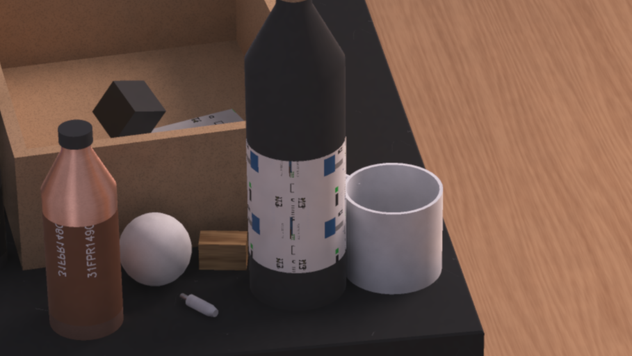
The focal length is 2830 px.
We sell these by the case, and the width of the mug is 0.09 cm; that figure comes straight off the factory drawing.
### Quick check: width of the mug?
Roughly 0.09 m. The 0.09 cm figure must have the wrong number or unit.

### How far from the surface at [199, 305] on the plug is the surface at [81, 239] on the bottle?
0.14 m

